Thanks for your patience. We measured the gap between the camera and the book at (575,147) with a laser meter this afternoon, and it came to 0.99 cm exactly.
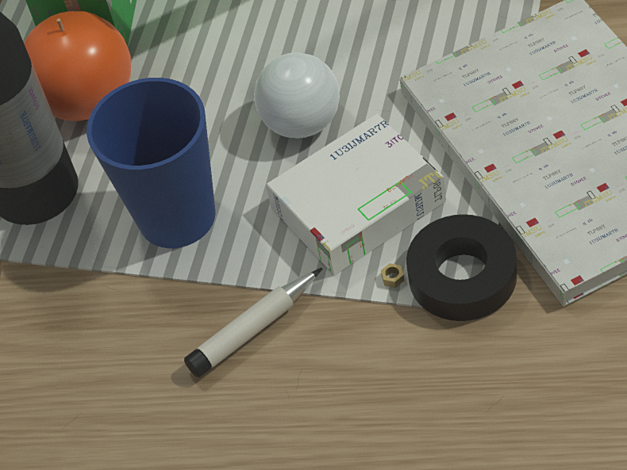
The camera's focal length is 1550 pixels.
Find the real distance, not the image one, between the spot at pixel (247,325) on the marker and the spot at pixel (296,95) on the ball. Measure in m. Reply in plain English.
~0.16 meters
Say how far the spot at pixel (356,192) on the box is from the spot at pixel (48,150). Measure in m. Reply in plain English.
0.199 meters
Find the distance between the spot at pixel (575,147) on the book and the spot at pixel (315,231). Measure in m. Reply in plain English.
Estimated: 0.177 meters.
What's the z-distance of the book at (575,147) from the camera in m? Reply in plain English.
That 0.99 cm doesn't fit this picture. I'd estimate 0.989 meters.
